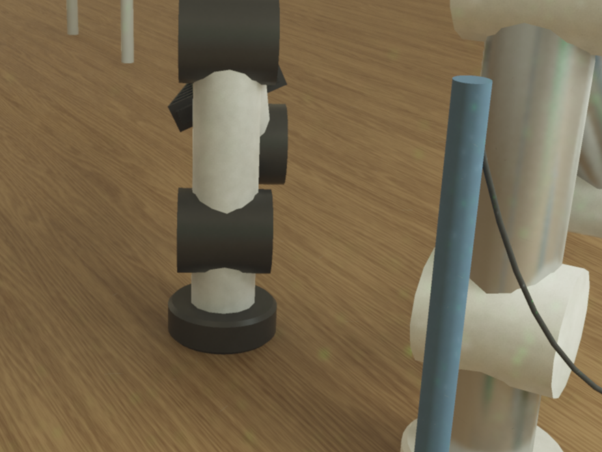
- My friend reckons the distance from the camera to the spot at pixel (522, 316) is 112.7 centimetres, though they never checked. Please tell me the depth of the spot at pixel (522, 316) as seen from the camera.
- 69.1 centimetres.
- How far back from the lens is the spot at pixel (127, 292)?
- 109.7 centimetres.
